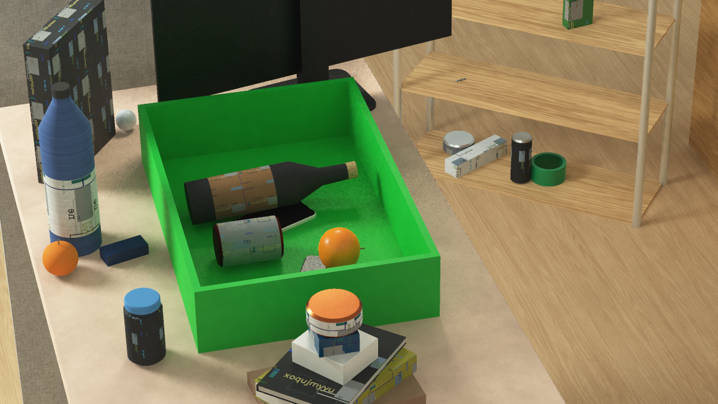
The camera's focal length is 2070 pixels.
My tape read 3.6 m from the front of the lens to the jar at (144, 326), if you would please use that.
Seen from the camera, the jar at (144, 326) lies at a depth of 3.6 m.
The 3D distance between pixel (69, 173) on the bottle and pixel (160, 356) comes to 0.42 m.
